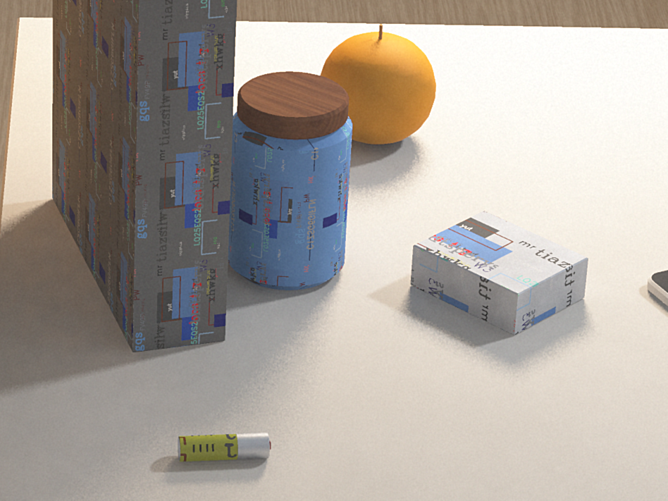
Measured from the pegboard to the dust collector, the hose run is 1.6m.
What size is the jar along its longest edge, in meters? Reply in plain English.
Maybe 0.13m.
